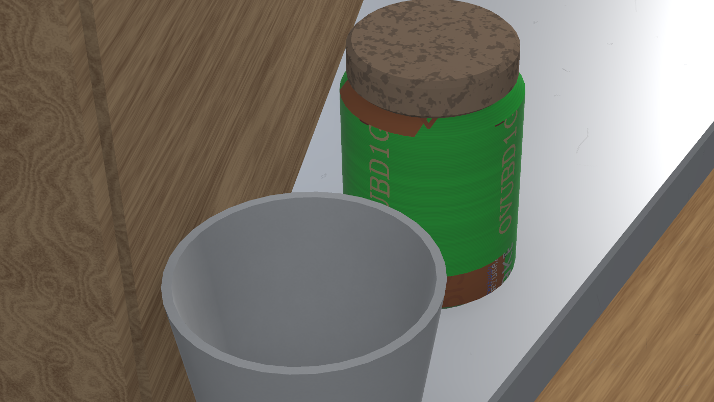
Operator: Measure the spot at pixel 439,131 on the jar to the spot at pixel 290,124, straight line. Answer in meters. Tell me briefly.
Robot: Approximately 0.117 meters.
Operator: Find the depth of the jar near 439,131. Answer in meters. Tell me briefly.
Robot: Roughly 0.476 meters.
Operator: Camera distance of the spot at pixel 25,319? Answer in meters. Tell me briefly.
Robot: Roughly 0.396 meters.
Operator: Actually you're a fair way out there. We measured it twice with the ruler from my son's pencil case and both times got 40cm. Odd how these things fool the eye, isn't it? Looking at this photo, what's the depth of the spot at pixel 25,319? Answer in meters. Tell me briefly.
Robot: Based on your figure, 0.4 meters.
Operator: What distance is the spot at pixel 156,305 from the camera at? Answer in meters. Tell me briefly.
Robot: The camera is 0.418 meters from the spot at pixel 156,305.
